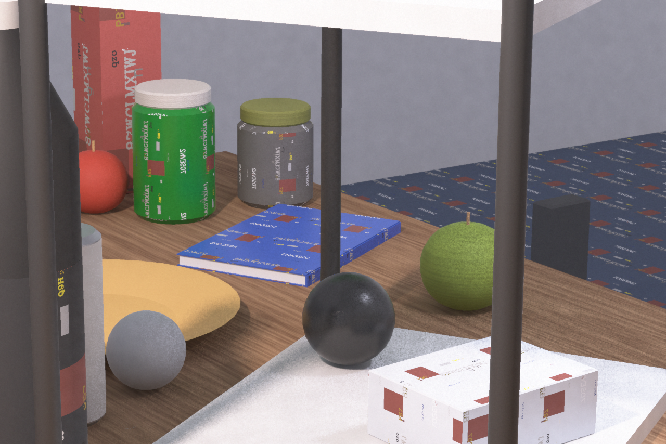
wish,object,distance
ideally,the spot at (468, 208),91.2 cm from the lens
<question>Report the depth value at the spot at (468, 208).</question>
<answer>around 493.9 cm</answer>
